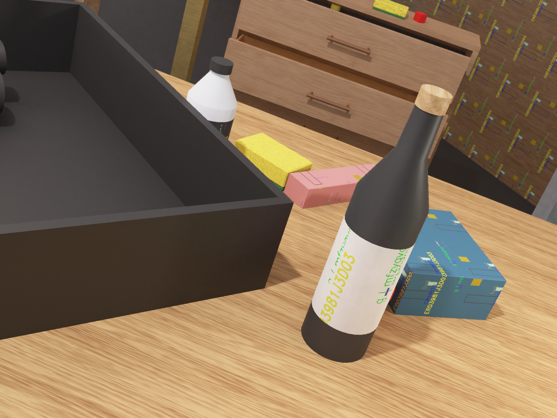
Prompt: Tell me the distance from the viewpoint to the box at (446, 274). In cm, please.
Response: ~86.3 centimeters

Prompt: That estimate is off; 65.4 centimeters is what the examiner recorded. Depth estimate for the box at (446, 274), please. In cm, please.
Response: 65.4 centimeters

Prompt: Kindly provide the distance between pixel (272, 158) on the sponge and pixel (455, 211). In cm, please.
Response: ~24.7 centimeters

